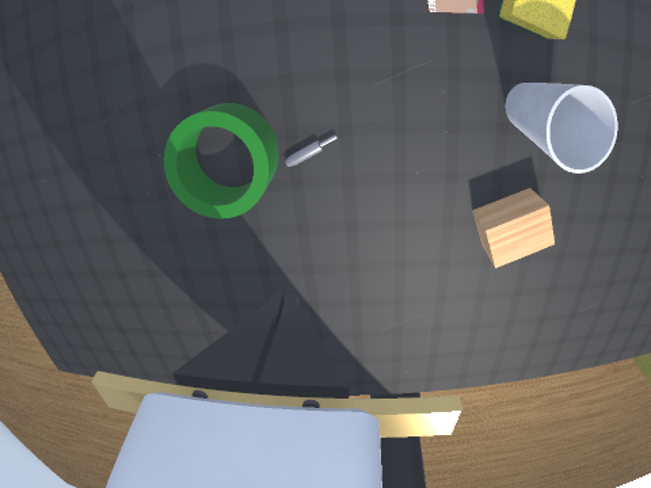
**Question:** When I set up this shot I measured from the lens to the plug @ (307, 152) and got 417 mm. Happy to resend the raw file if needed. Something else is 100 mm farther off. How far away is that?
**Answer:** 517 mm

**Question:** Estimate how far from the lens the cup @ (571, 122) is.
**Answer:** about 325 mm

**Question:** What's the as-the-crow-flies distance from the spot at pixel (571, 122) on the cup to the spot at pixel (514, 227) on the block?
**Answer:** about 144 mm

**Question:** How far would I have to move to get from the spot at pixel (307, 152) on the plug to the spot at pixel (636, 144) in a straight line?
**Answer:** about 472 mm

